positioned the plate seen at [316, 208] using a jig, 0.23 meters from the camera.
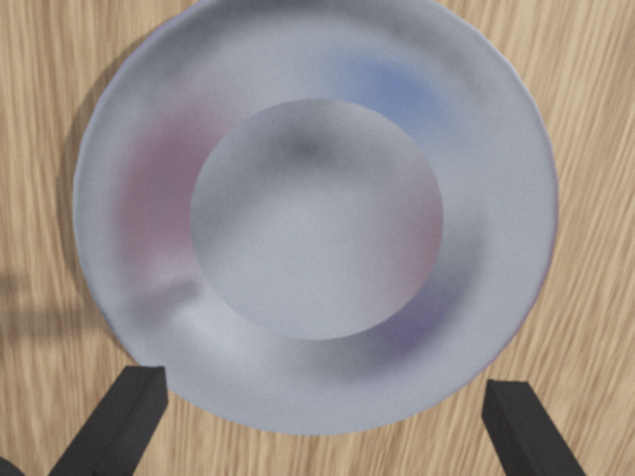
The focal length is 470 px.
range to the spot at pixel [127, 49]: 0.208 meters
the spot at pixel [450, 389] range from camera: 0.243 meters
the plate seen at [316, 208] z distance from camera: 0.23 meters
